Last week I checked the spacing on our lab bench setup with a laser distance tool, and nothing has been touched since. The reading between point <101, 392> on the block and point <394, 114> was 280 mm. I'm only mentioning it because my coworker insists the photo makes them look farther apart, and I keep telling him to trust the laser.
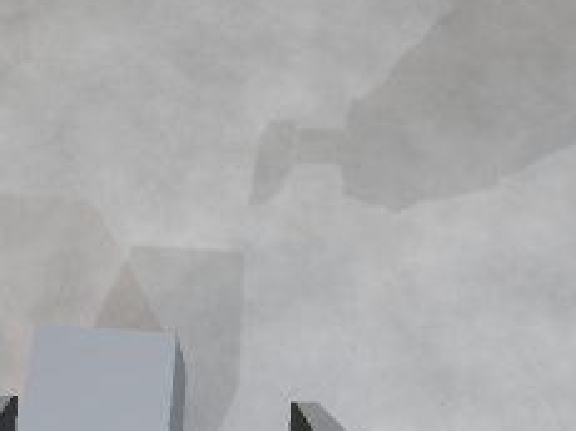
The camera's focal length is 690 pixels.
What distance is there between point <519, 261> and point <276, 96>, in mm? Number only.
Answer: 185
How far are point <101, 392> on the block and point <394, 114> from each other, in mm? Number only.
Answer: 280
